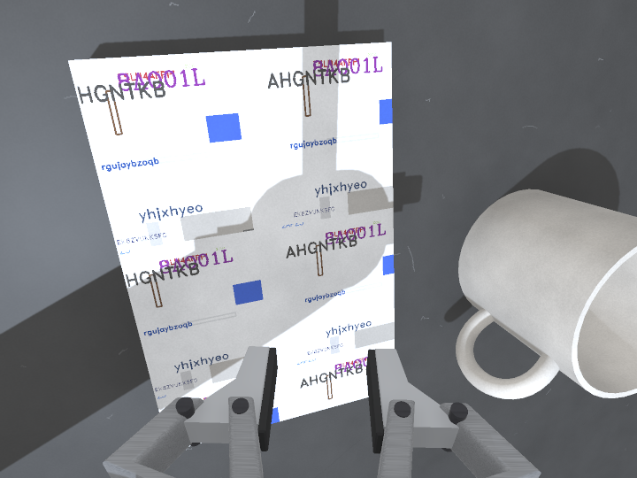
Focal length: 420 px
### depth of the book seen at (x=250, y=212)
18.7 centimeters

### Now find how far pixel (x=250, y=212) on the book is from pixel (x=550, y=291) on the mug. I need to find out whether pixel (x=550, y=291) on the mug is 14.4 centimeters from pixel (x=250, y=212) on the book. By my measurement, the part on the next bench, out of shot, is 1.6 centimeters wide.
14.5 centimeters

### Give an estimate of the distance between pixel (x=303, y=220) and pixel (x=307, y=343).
6.6 centimeters

